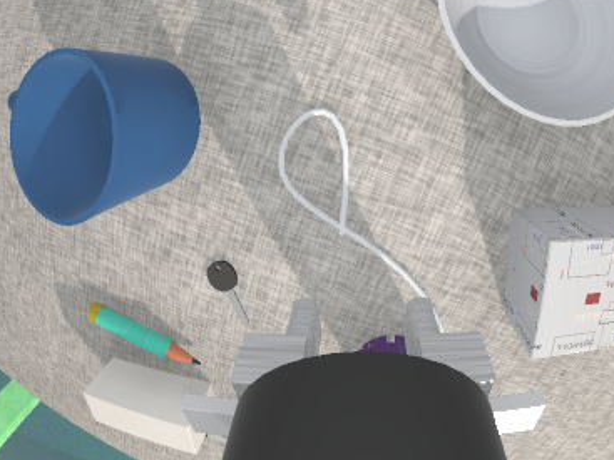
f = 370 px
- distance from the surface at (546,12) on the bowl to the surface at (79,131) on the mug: 29.2 cm
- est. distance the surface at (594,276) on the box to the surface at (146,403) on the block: 31.4 cm
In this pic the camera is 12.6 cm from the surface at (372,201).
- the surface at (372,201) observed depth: 12.6 cm
